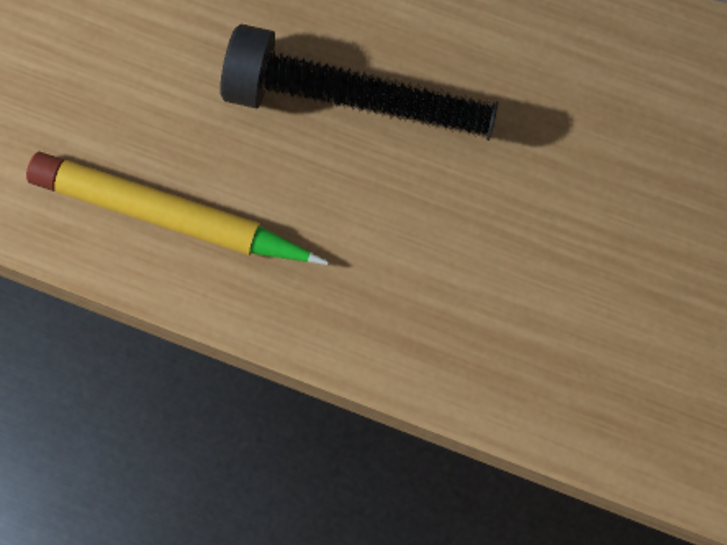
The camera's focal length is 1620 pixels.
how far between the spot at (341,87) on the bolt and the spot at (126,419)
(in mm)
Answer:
Approximately 868 millimeters.
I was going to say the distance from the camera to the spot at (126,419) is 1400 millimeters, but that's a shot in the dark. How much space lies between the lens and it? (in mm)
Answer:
It's roughly 1434 millimeters from the lens.
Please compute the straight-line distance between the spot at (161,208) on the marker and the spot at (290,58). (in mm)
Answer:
~76 millimeters
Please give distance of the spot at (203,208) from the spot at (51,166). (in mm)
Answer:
Close to 60 millimeters.
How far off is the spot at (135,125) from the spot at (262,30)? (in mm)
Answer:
My estimate is 63 millimeters.
